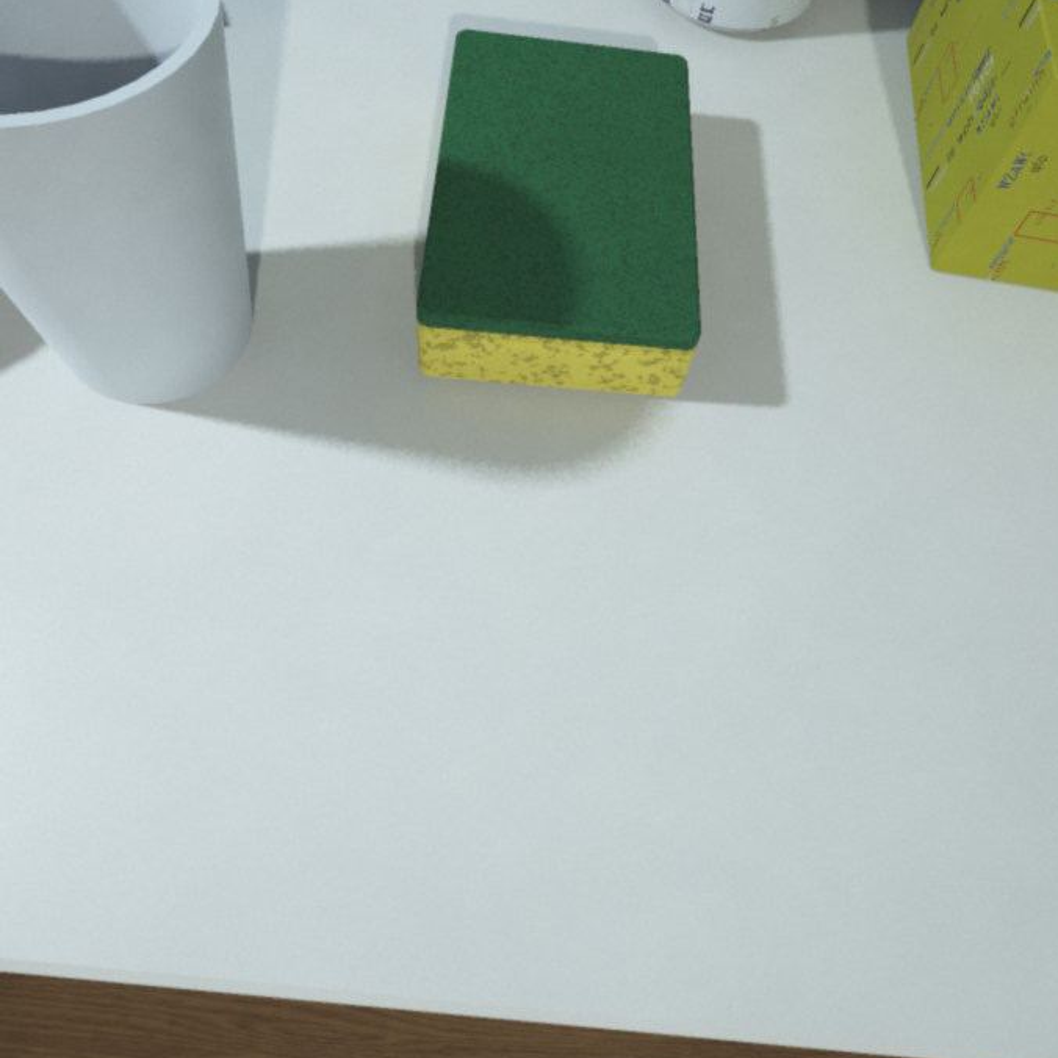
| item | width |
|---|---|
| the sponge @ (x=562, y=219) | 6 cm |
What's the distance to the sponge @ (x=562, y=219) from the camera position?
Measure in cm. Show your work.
True size = 6.0 cm (your figure)
Edge pixels: (433, 201), (695, 223)
Size in pixels = sqrt((695 - 433)^2 + (223 - 201)^2) = 263 px
Focal length: about 980 px
Distance = focal length * true size / size in pixels = 980 * 6.0 / 263 = 22.4 cm
